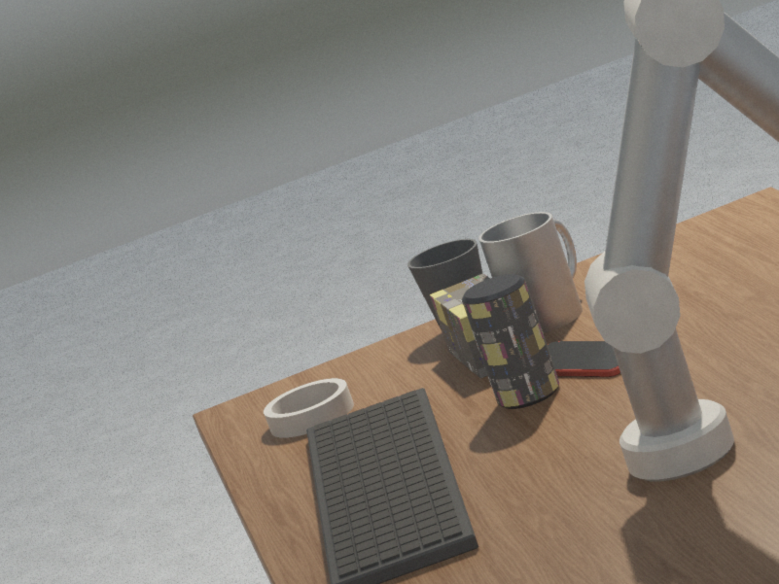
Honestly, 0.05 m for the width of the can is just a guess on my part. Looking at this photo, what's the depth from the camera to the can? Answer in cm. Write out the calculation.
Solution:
Actual span ≈ 6.4 cm
Opposite edges: (480, 352), (542, 331)
Span in the image = sqrt((542 - 480)^2 + (352 - 331)^2) = 65 px
Focal length ≈ 2190 px
Depth = focal length * actual span / span in the image = 2190 * 6.4 / 65 = 215.6 cm
